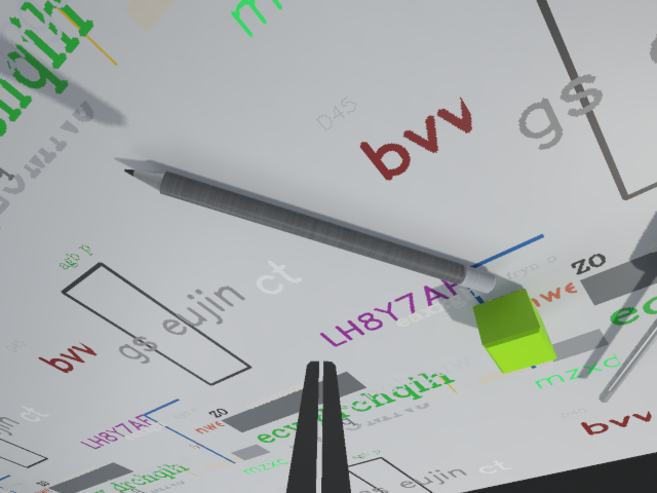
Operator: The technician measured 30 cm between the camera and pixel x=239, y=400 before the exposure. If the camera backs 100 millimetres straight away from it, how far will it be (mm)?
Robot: 400
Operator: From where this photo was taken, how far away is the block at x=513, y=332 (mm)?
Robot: 200
